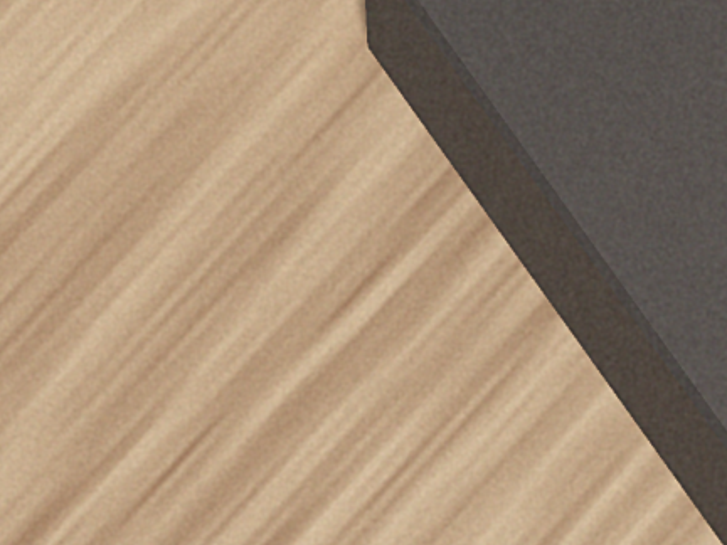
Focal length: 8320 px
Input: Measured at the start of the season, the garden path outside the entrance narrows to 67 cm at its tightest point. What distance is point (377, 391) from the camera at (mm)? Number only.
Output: 734
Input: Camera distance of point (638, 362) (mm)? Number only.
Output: 716
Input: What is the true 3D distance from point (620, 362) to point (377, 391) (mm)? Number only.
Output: 24
